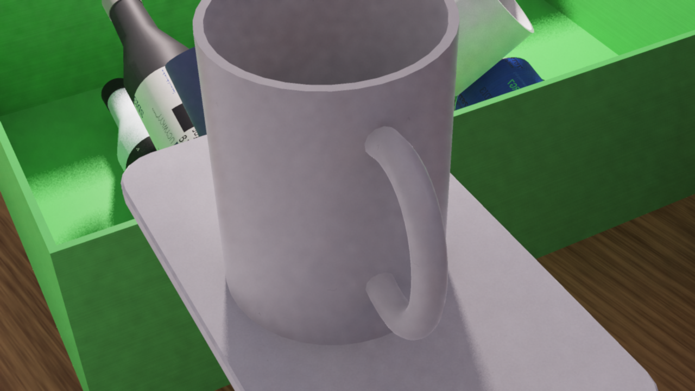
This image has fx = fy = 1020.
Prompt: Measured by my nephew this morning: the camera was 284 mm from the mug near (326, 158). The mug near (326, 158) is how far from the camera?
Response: 284 mm

